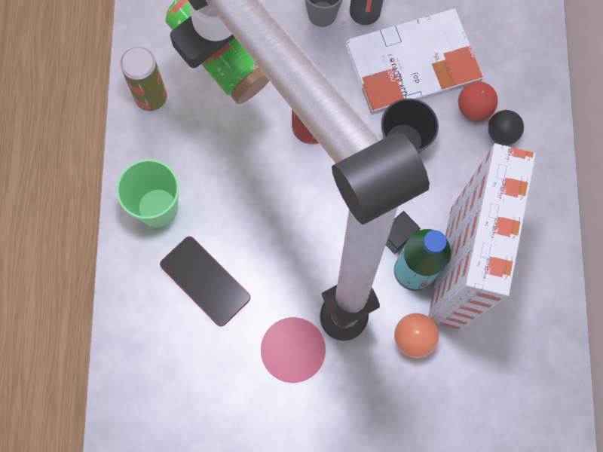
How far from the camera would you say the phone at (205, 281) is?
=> 134.1 centimetres
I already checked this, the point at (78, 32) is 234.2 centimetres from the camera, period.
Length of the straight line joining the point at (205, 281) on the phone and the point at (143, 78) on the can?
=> 32.1 centimetres
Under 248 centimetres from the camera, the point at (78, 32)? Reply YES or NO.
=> YES
